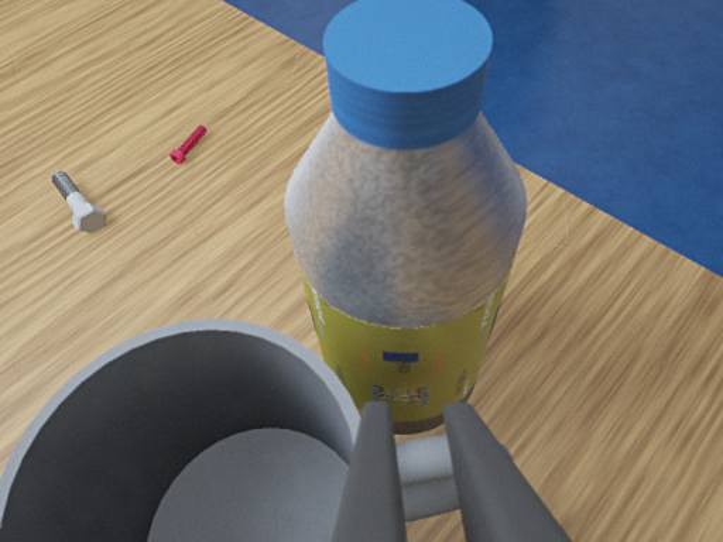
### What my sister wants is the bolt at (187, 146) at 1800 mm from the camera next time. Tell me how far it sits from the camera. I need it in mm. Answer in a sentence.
It's about 278 mm away.

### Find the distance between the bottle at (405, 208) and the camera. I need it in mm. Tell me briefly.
Roughly 109 mm from the viewpoint.

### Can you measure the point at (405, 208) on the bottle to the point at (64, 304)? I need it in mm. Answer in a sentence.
That's roughly 188 mm.

